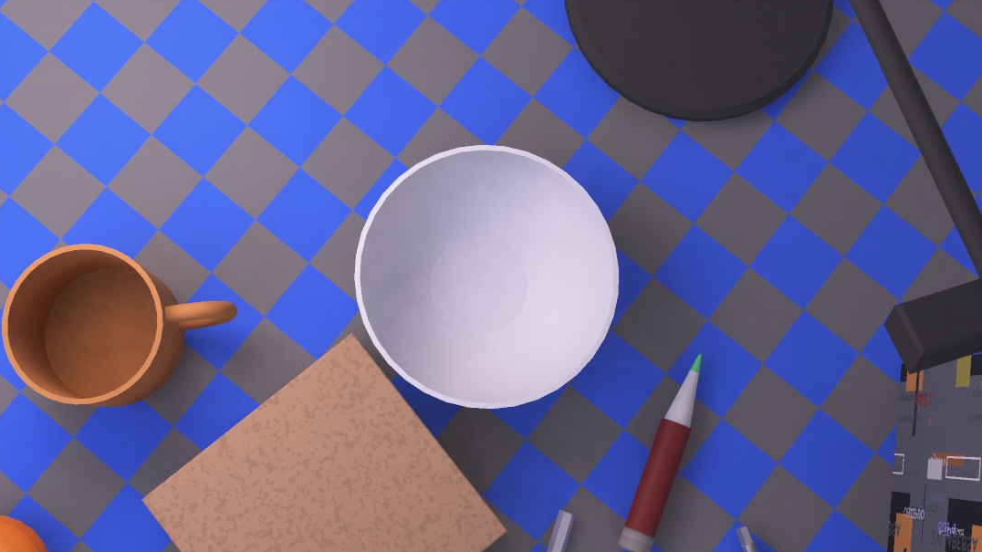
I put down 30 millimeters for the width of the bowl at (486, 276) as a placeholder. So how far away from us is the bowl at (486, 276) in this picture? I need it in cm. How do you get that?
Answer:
Actual span ≈ 15.0 cm
Edges: (369, 335), (603, 218)
Span in the image = √((603 - 369)² + (335 - 218)²) = 262 px
Focal length ≈ 1390 px
Depth = focal length × actual span / span in the image = 1390 × 15.0 / 262 = 79.6 cm
